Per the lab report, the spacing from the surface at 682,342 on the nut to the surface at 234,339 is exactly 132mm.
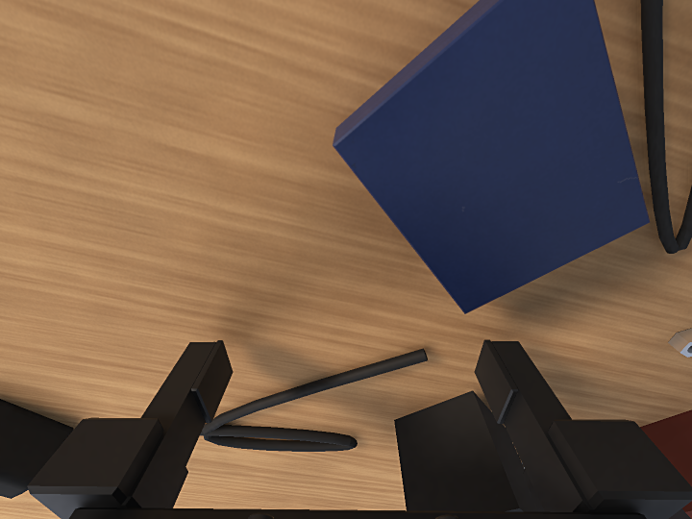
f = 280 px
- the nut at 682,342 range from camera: 83mm
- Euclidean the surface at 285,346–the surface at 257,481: 105mm
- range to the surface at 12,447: 100mm
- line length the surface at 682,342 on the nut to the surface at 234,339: 132mm
